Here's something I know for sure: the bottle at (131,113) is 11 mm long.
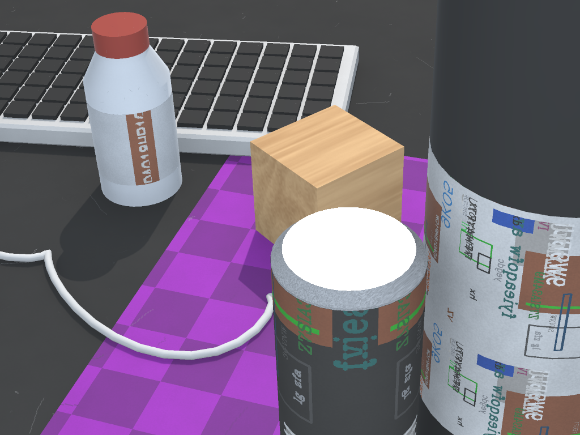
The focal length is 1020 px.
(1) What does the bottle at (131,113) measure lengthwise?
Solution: It looks closer to 11.1 cm, so I'd double-check that 11 mm.
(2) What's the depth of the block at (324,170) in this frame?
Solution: Looks like 51.4 cm.
